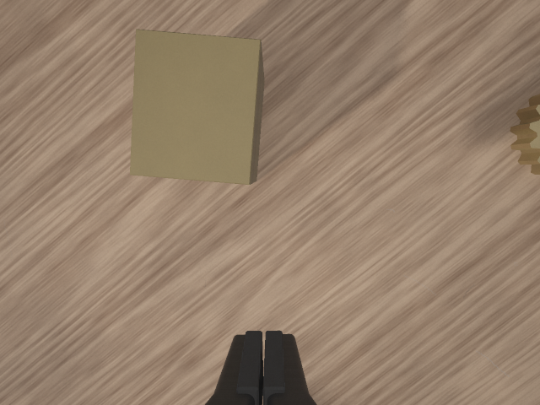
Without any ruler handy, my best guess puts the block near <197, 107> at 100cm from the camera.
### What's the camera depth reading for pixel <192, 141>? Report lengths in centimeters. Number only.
13.2

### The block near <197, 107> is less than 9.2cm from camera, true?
nope

